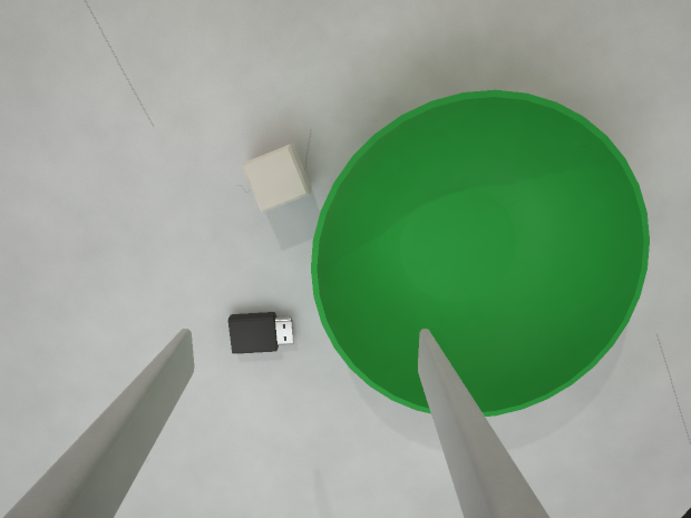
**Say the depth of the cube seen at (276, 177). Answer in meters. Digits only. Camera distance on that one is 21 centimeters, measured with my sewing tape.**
0.21

